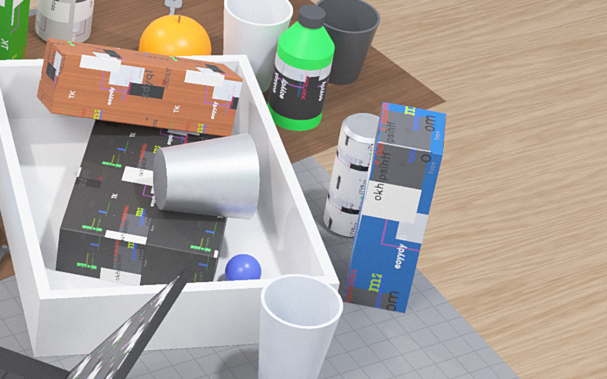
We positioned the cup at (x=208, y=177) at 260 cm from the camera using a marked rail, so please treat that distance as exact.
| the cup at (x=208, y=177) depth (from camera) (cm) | 260 |
